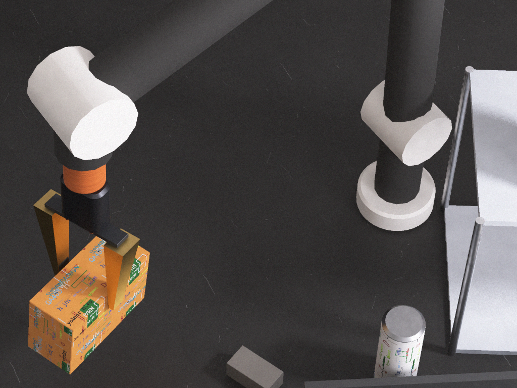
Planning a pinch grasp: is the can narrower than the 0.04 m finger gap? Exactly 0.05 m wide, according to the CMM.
no
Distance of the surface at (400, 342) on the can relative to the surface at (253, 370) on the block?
0.19 m
